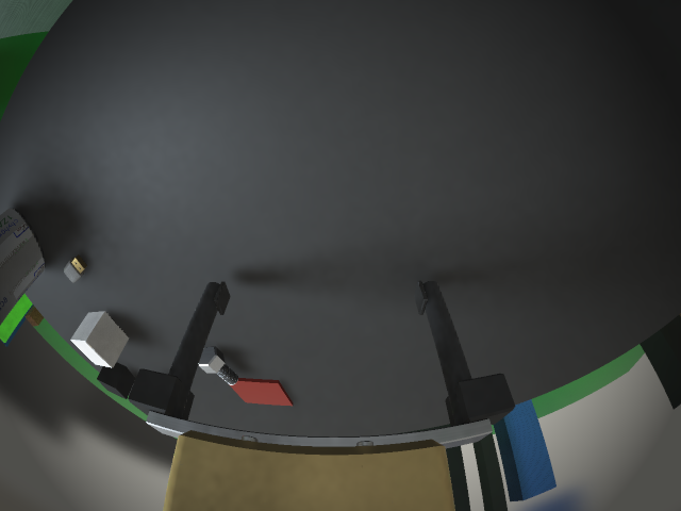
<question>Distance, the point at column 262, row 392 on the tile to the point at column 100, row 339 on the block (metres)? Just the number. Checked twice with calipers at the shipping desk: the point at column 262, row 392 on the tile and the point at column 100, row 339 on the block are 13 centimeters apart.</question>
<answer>0.13</answer>
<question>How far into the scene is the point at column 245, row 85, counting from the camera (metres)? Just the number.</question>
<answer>0.069</answer>
